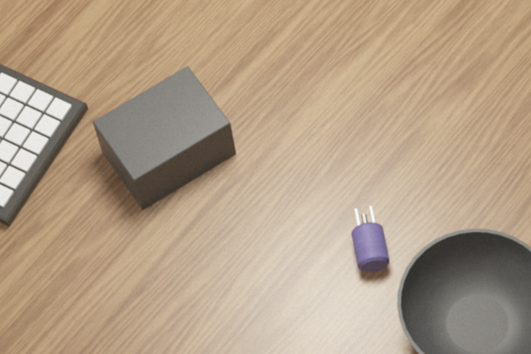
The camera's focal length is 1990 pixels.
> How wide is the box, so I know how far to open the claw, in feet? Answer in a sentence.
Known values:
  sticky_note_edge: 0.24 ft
The box measures 0.3 ft across.
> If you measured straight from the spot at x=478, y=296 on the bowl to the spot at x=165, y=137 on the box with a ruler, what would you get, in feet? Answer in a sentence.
Measured in 3D, the distance from the spot at x=478, y=296 on the bowl to the spot at x=165, y=137 on the box is 1 ft.
